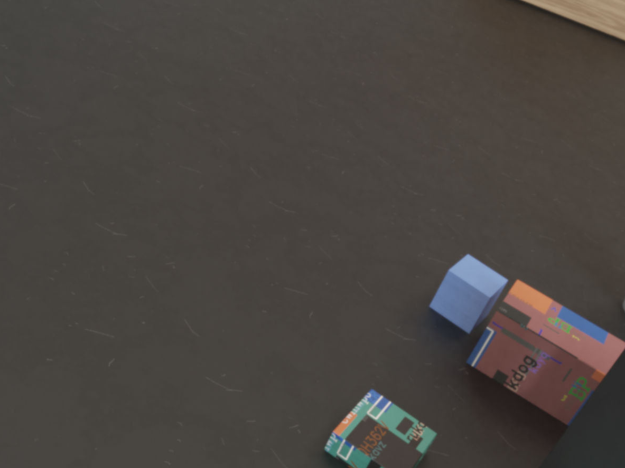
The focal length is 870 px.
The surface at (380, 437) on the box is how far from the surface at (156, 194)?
About 378 millimetres
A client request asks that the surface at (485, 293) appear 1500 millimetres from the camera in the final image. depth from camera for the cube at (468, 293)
About 909 millimetres
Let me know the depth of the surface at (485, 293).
About 900 millimetres
